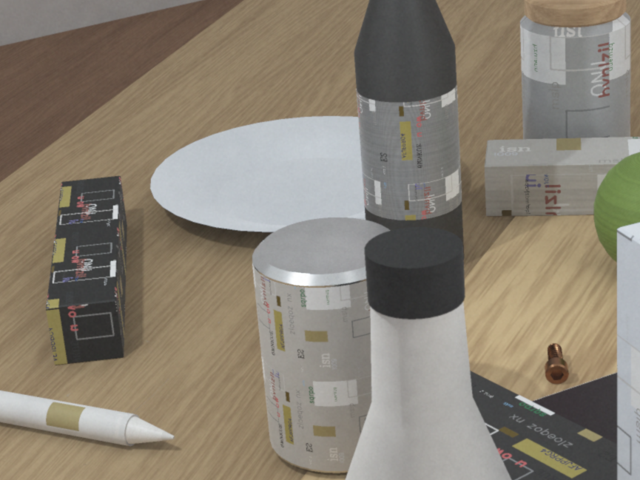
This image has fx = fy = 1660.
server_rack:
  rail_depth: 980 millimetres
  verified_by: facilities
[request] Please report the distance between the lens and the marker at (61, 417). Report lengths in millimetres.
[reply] About 865 millimetres.
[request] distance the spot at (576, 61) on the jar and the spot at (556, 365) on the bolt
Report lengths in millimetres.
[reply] About 291 millimetres.
